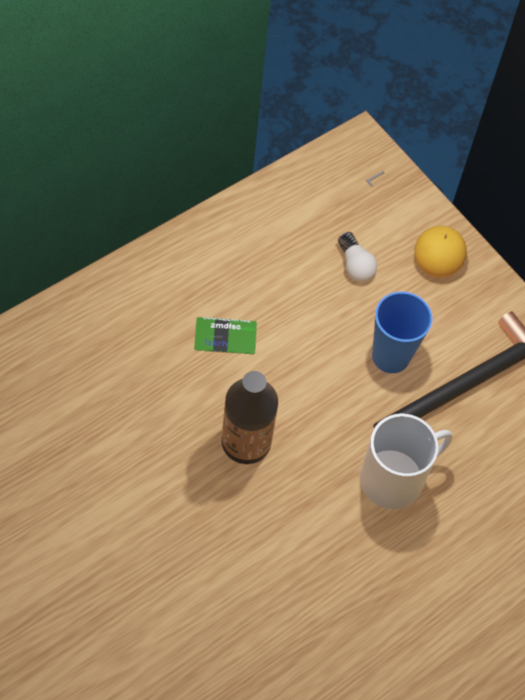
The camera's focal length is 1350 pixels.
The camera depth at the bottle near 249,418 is 1.7 metres.
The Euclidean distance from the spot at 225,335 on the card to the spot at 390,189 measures 0.4 metres.
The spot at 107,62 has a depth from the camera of 2.1 metres.
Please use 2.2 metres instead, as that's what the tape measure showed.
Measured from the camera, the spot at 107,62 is 2.2 metres away.
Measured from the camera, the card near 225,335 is 2 metres away.
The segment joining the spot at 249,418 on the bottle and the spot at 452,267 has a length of 0.5 metres.
